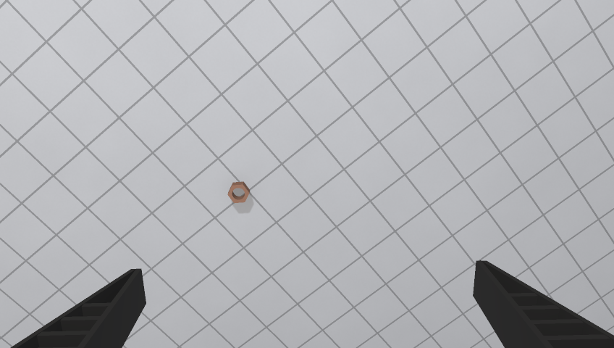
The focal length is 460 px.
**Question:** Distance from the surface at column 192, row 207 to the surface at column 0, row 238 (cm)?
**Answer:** 10

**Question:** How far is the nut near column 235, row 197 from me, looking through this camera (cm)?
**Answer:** 24

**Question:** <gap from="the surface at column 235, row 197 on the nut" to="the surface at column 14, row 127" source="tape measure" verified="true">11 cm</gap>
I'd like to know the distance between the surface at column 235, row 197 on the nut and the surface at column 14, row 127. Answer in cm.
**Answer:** 11

